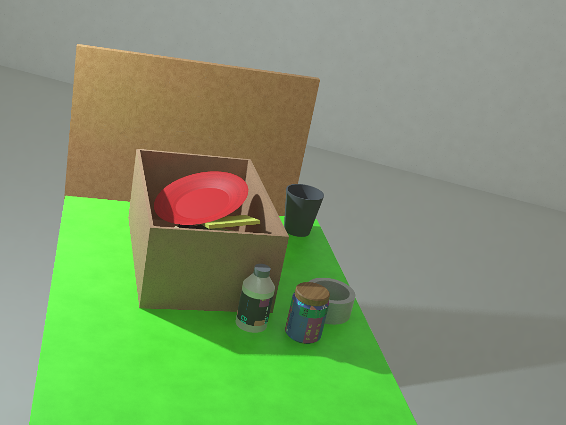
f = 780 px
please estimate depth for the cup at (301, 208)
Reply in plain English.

The camera sees the cup at (301, 208) at a depth of 1.83m.

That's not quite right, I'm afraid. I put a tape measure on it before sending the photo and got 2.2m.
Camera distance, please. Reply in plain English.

The depth of the cup at (301, 208) is 2.2m.

